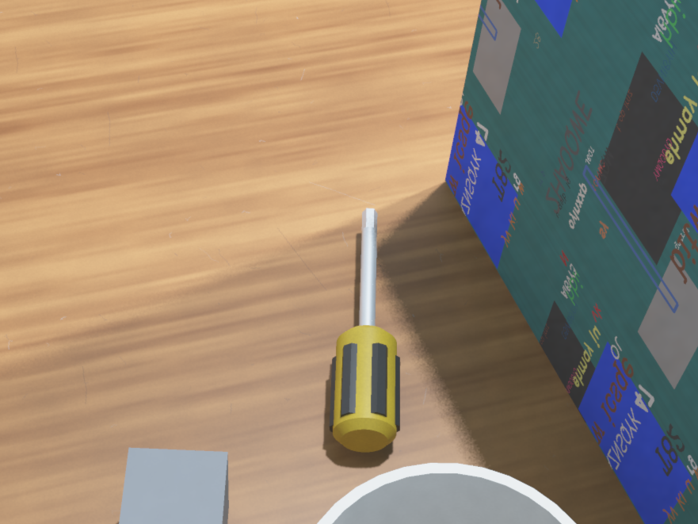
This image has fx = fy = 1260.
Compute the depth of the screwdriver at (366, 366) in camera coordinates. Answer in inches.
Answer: About 17.8 inches.
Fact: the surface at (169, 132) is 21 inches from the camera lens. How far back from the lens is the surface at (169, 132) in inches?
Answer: 21 inches.
